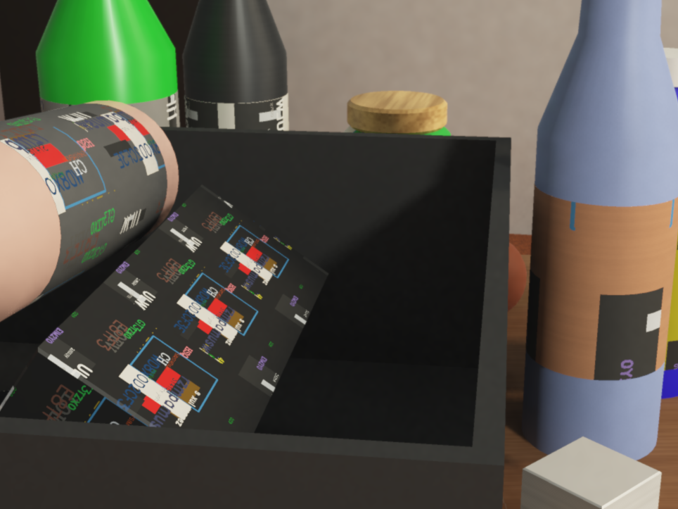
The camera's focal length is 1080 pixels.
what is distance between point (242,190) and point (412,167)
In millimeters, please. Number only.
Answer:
84
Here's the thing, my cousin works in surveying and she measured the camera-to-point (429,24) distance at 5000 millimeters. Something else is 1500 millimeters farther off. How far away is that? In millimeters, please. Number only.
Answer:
6500
